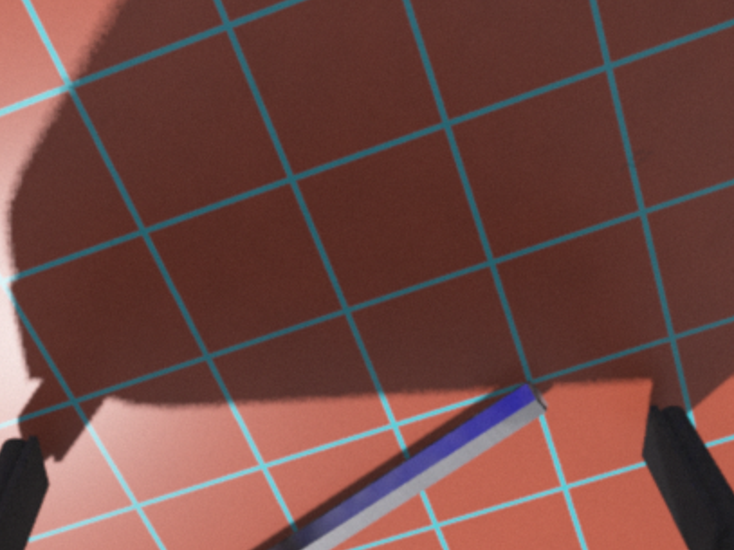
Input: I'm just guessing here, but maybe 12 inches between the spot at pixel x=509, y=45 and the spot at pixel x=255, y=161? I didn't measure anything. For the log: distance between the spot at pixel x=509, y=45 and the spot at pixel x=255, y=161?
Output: 1.5 inches.
